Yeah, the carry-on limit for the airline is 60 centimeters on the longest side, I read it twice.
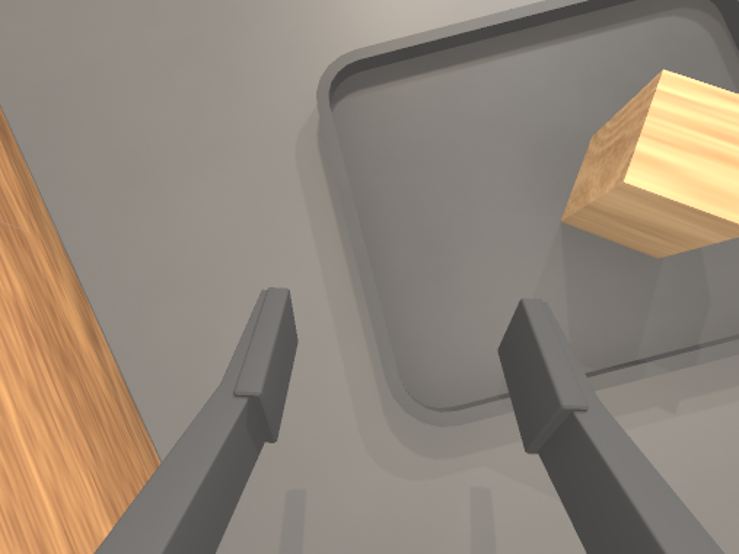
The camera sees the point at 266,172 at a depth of 17.3 centimeters.
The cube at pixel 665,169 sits 11.8 centimeters from the camera.
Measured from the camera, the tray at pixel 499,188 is 16.4 centimeters away.
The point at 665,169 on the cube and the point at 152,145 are 21.2 centimeters apart.
